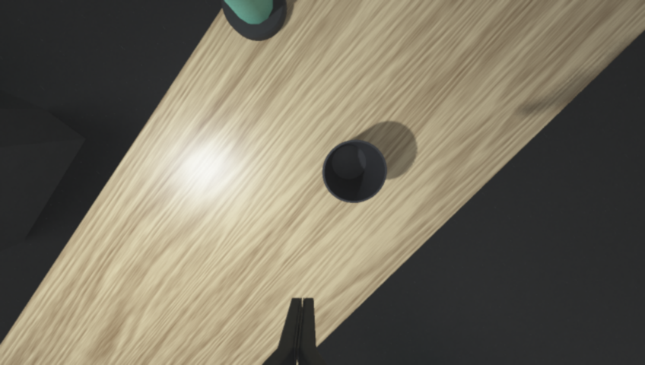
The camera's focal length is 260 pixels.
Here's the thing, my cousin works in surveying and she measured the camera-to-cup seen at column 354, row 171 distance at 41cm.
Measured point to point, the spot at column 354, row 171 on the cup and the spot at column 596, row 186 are 139cm apart.
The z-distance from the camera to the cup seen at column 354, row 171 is 41cm.
